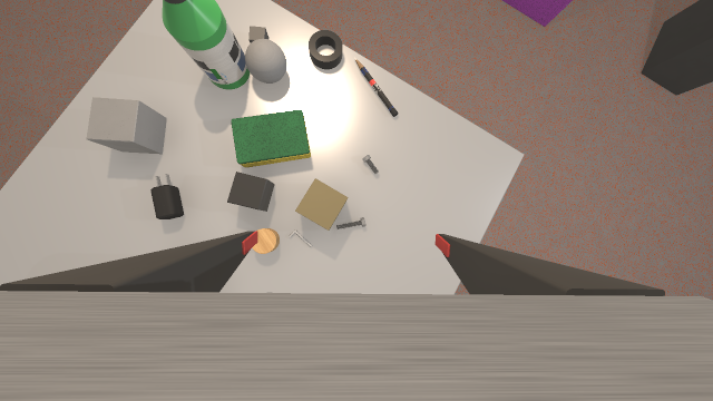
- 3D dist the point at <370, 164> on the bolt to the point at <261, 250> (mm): 199
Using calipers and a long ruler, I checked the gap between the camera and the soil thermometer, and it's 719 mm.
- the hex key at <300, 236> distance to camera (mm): 367
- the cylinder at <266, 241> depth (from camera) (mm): 344
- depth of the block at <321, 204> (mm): 327
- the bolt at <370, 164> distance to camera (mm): 381
